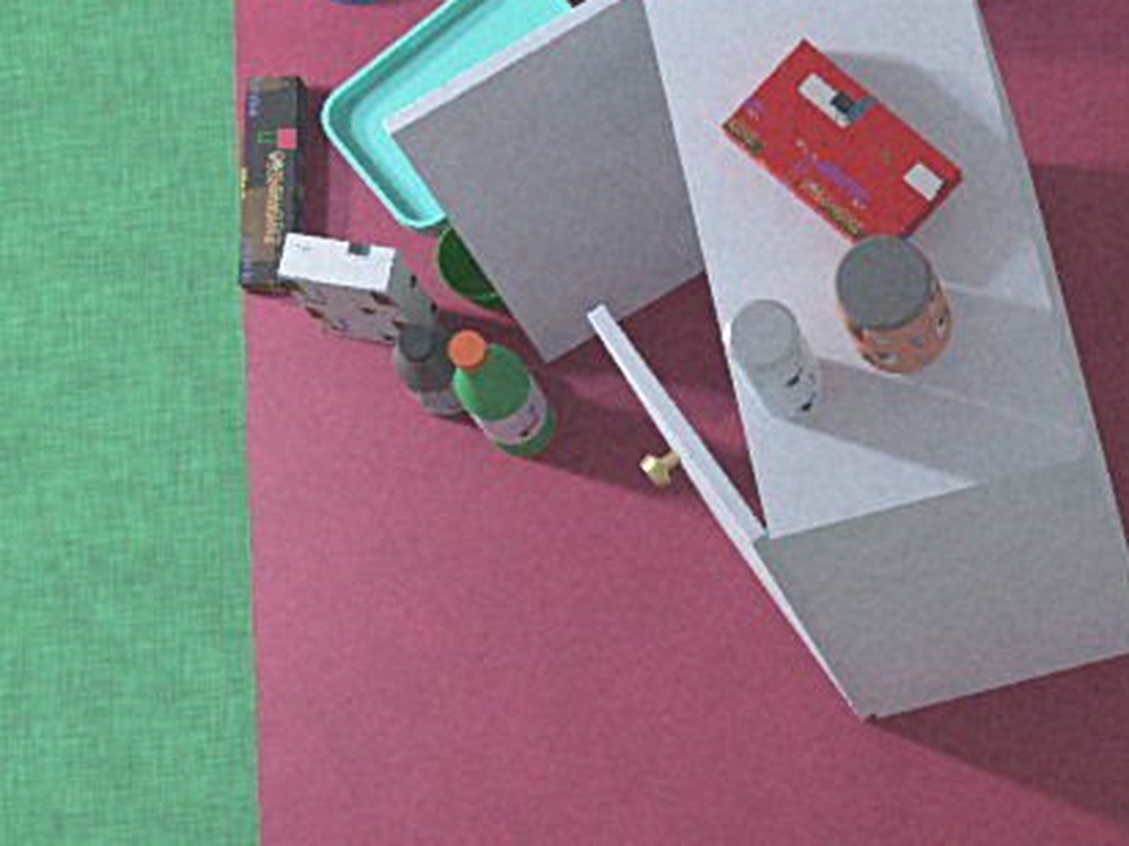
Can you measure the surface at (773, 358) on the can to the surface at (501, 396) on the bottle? 0.7 m.
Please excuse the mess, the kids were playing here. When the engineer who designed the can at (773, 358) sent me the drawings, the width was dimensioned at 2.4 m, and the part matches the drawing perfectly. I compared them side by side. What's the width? That 2.4 m doesn't fit this picture. I'd estimate 0.05 m.
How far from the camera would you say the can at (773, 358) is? 3.44 m.
